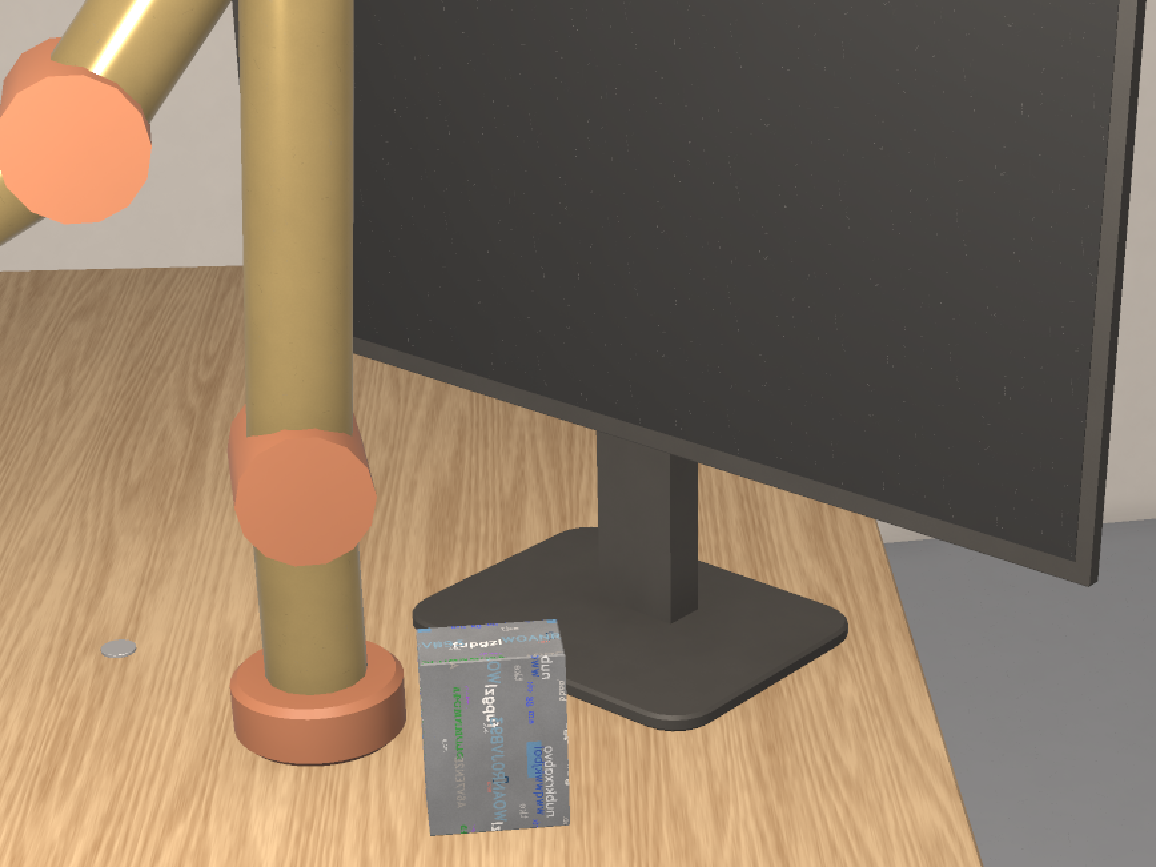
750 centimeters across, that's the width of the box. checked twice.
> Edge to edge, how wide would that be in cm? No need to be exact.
Roughly 7 centimeters. The 750 centimeters figure must have the wrong number or unit.
